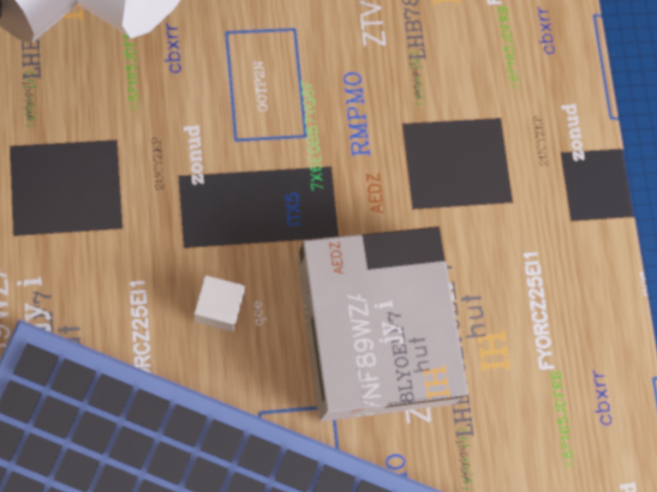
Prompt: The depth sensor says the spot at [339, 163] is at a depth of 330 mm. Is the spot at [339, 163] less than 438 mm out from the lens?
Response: Yes.

